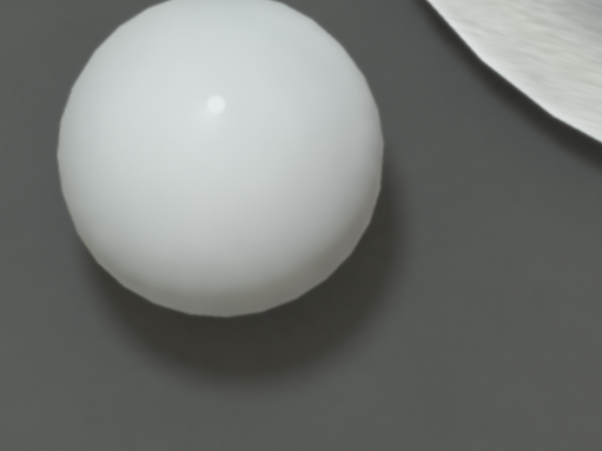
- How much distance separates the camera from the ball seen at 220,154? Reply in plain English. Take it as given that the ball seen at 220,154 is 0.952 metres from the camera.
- The camera sees the ball seen at 220,154 at a depth of 0.952 metres.
